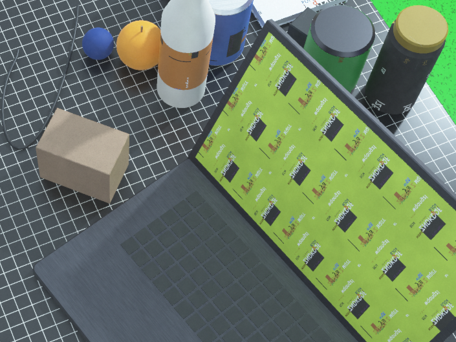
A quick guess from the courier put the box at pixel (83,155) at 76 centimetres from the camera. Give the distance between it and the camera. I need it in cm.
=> Its depth is about 104 centimetres.
